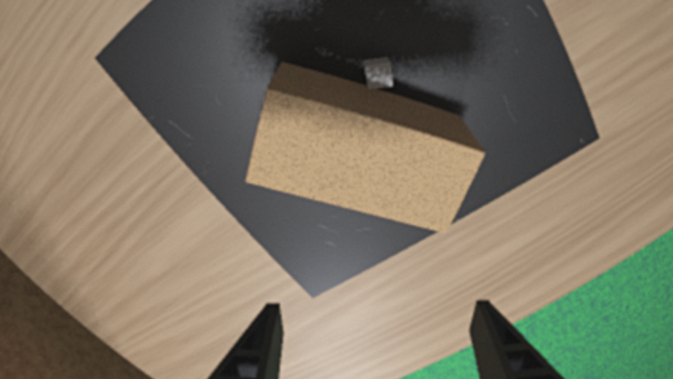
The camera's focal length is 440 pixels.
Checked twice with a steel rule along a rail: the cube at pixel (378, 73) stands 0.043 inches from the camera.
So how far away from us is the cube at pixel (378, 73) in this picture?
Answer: It looks closer to 11.8 inches, so I'd double-check that 0.043 inches.
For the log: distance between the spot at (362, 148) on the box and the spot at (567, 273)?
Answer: about 11.4 inches
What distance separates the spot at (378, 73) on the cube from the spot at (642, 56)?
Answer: about 9.1 inches
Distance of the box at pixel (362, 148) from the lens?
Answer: about 10.6 inches
